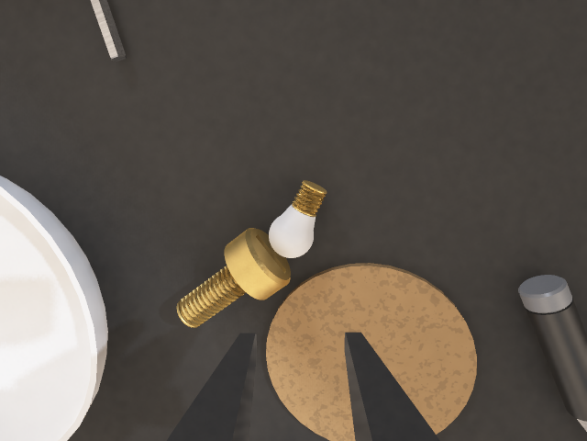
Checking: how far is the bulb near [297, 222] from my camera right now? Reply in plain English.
The z-distance from the camera to the bulb near [297, 222] is 16.1 centimetres.
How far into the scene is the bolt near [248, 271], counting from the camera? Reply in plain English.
Along the camera's viewing axis, the bolt near [248, 271] is 15.6 centimetres out.
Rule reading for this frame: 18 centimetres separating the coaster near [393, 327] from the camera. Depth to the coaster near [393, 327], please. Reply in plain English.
The distance from the camera to the coaster near [393, 327] is 18 centimetres.
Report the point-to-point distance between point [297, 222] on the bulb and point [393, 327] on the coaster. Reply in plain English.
Straight-line distance, point [297, 222] on the bulb to point [393, 327] on the coaster: 7 centimetres.
